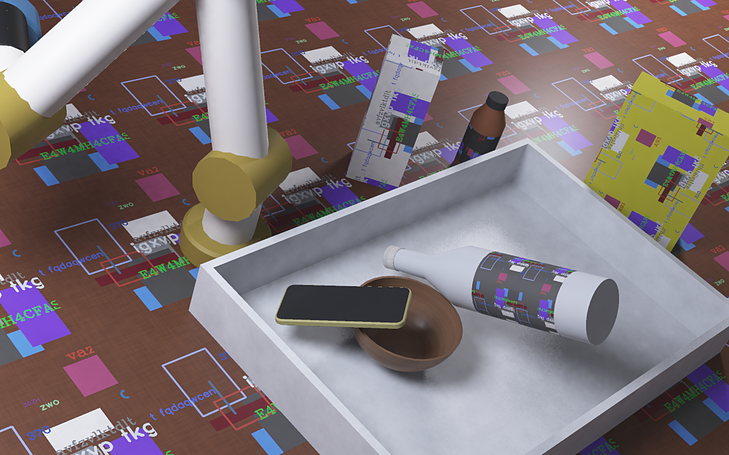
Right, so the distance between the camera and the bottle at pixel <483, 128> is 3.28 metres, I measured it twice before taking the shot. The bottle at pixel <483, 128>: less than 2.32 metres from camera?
no
